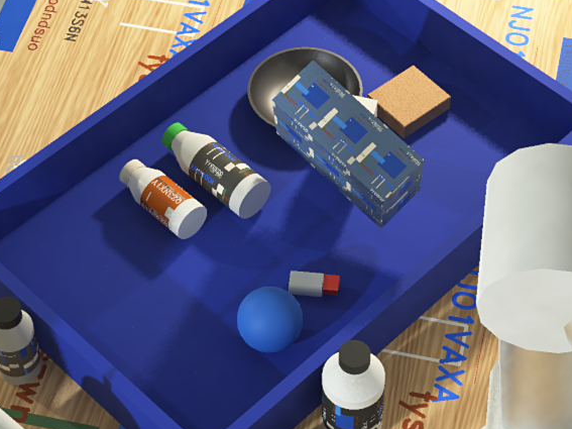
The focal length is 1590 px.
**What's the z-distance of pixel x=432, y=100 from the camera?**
5.9 ft.

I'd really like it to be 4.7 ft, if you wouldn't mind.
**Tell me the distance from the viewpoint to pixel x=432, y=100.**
5.9 ft.

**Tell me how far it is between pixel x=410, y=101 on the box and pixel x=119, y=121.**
1.1 ft.

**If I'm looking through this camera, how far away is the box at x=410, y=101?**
5.9 ft.

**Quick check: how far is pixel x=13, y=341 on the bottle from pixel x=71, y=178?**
0.8 ft.

